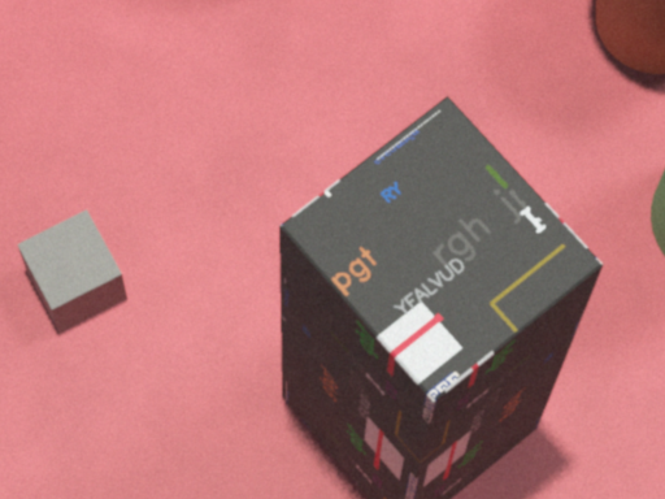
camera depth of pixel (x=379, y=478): 0.805 m
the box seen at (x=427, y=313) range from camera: 0.67 m
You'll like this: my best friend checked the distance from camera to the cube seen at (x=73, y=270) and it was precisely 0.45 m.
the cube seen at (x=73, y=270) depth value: 0.45 m
